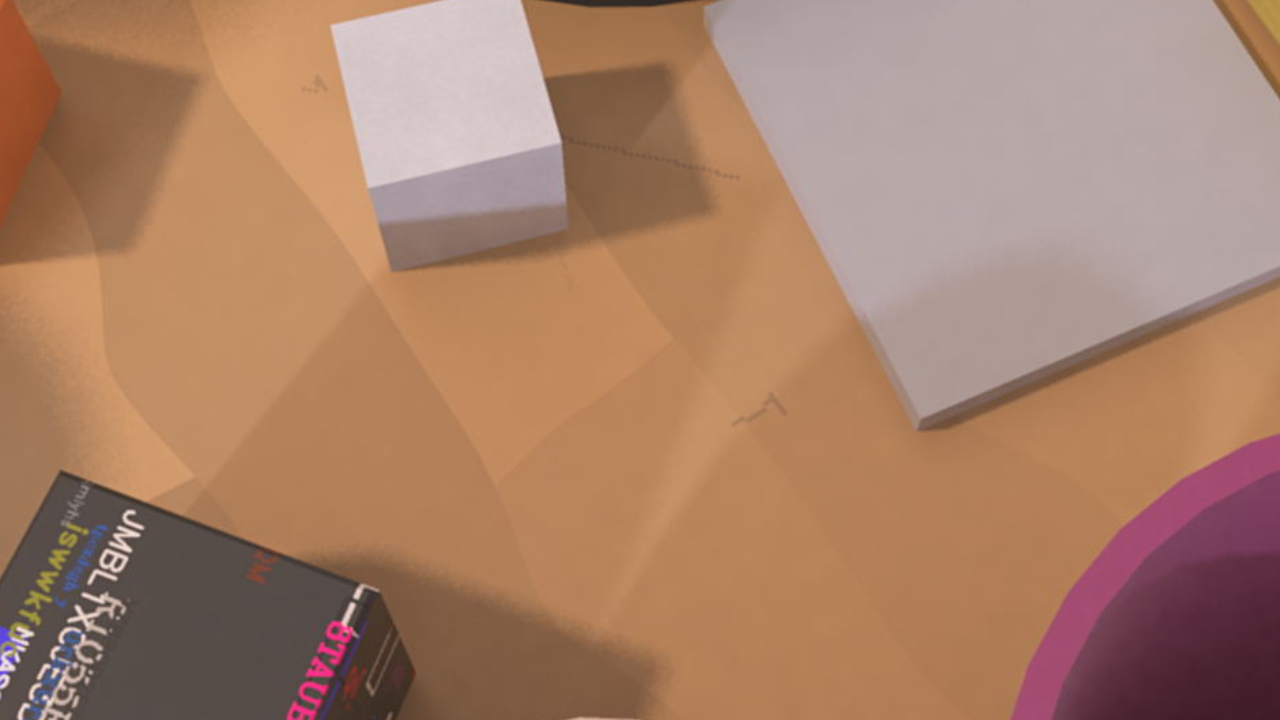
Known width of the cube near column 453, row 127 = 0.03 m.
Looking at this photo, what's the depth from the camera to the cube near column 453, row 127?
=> 0.299 m
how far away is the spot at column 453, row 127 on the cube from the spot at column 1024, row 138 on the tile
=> 0.098 m
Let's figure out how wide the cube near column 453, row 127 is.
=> 0.03 m
